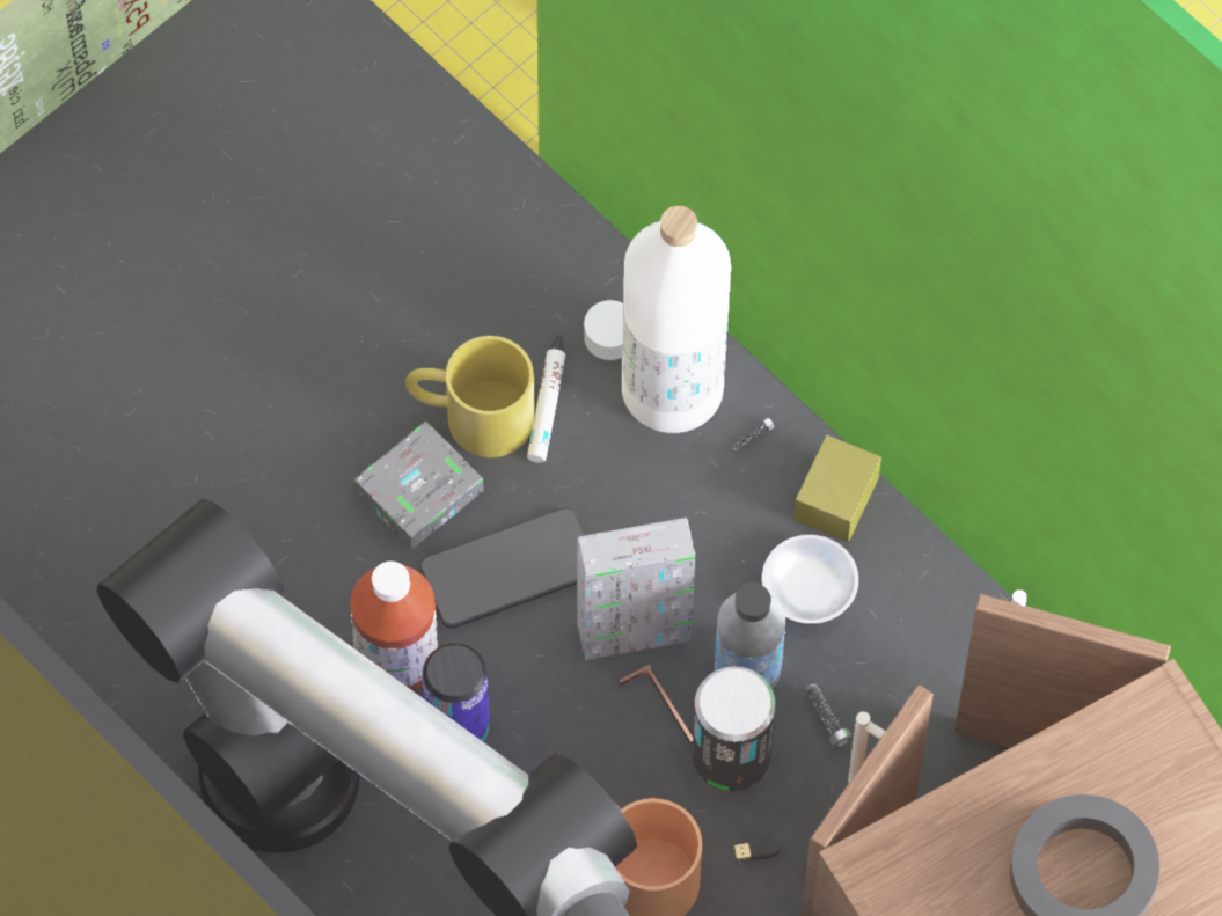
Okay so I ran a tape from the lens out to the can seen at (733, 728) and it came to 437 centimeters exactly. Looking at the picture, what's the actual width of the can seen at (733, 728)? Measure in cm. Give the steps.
Distance ≈ 437.0 cm (from the question)
Endpoints: (694, 727), (772, 731)
Size in pixels = √((772 - 694)² + (731 - 727)²) = 78 px
Focal length ≈ 5330 px
Physical size = distance × size in pixels / focal length = 437.0 × 78 / 5330 = 6.4 cm
